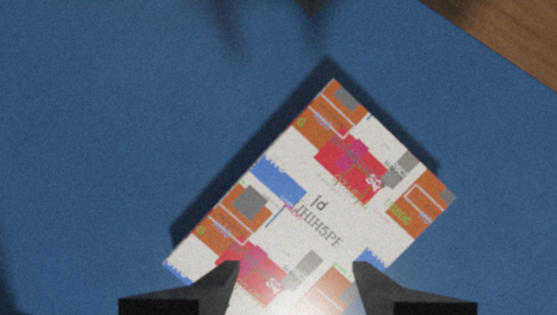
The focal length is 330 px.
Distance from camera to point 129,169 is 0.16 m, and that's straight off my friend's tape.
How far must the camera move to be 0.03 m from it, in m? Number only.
0.13

